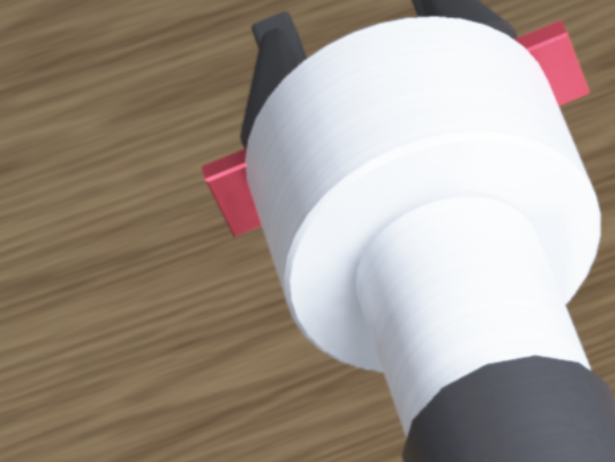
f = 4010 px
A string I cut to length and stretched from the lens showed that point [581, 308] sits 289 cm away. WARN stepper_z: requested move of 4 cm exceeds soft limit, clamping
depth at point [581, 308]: 289 cm.
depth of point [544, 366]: 103 cm.
